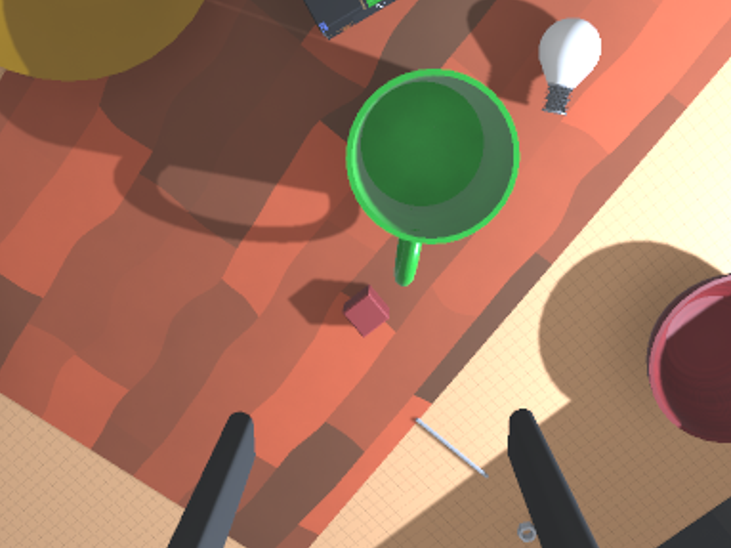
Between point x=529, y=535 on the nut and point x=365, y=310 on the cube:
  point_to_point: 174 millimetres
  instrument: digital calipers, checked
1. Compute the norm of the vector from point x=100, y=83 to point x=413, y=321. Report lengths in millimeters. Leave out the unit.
198
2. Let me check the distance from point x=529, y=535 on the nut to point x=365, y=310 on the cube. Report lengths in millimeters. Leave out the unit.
174
